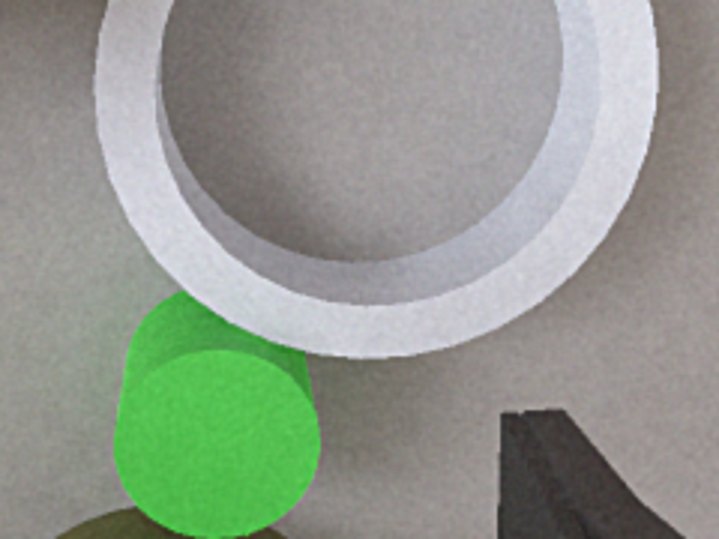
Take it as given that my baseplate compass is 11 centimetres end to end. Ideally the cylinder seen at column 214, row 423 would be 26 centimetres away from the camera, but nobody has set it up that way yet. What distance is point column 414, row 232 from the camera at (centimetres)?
about 24.7 centimetres
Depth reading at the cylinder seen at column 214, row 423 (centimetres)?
about 21.9 centimetres
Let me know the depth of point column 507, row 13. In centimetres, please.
about 23.5 centimetres
